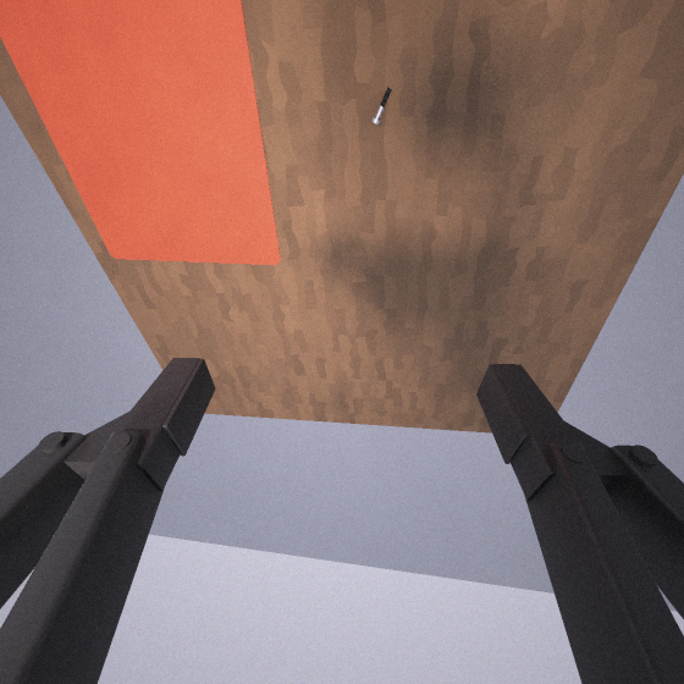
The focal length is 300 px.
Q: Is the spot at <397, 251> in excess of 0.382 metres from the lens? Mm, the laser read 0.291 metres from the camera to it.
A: no
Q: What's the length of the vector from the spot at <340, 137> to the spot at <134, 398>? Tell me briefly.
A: 1.948 metres
